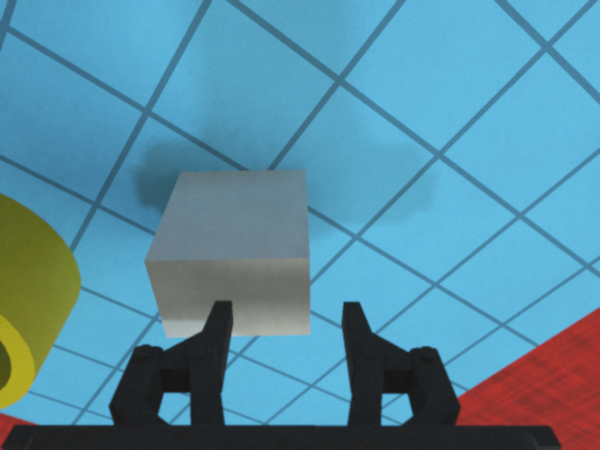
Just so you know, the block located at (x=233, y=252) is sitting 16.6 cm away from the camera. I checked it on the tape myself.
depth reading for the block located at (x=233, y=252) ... 16.6 cm.
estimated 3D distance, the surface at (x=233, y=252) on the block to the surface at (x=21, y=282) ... 11.2 cm.
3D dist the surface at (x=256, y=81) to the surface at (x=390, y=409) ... 26.4 cm.
